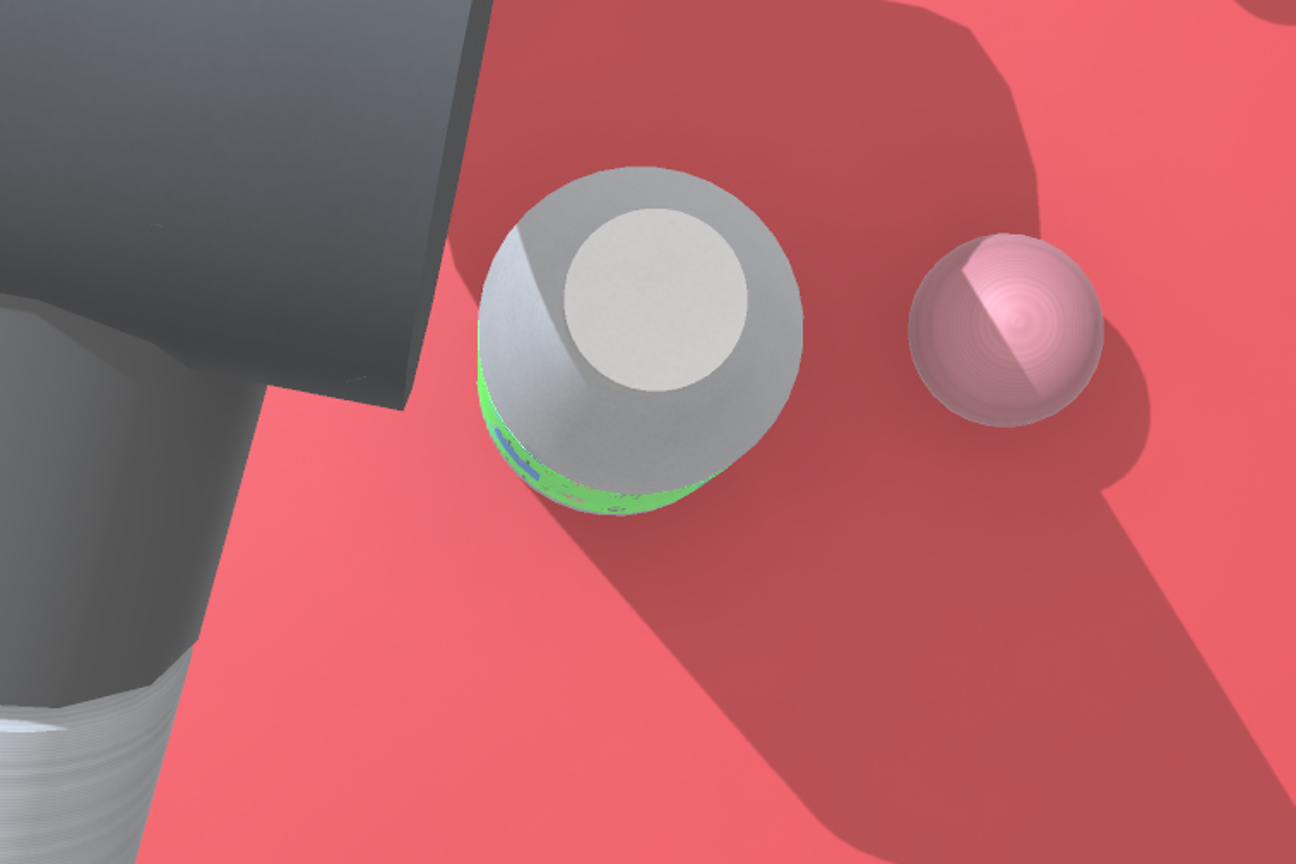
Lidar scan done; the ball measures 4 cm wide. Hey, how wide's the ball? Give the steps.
Actual span = 4.0 cm (from the question)
So the width is 4.0 cm.
